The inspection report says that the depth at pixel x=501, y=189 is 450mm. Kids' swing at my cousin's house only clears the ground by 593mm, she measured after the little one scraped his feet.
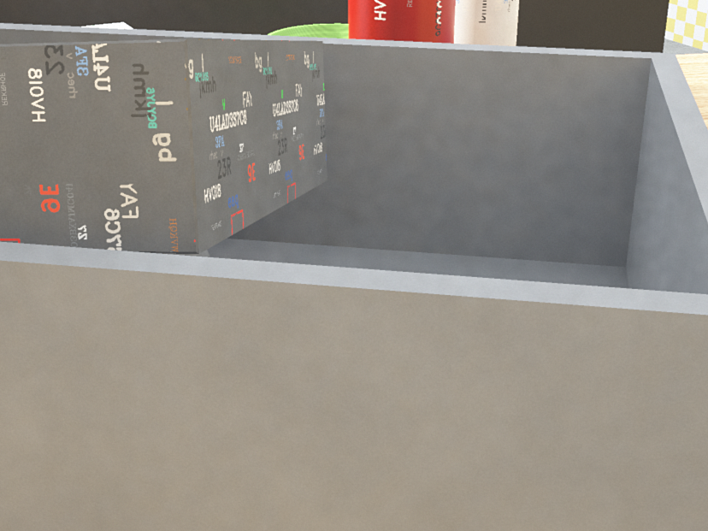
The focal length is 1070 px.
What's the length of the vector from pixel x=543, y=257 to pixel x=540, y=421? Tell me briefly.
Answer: 228mm
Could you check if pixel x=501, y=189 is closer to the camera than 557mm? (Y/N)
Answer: Y
